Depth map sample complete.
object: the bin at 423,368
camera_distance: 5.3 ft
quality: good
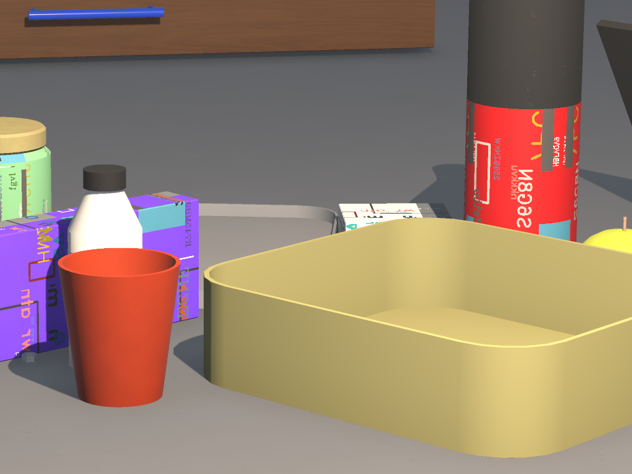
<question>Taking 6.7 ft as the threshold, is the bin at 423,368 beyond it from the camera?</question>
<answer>no</answer>
